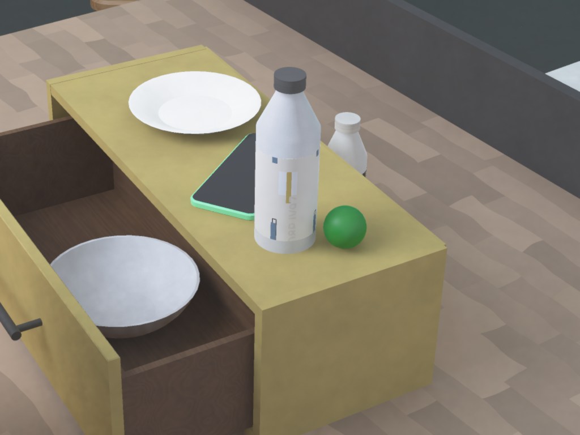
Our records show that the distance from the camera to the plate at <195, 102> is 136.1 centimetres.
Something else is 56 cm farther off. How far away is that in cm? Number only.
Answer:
192.1
